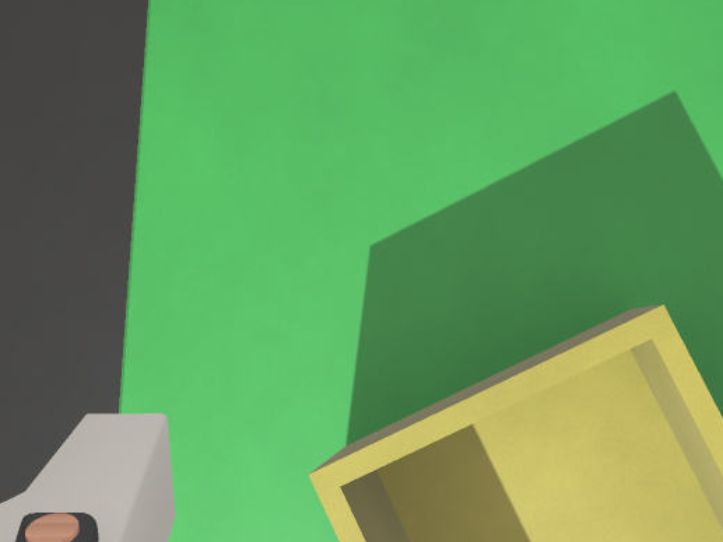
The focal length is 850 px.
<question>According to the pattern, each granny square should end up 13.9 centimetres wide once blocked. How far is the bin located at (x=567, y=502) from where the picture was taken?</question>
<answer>27.7 centimetres</answer>
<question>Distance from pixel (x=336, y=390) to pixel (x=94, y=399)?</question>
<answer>101.7 centimetres</answer>
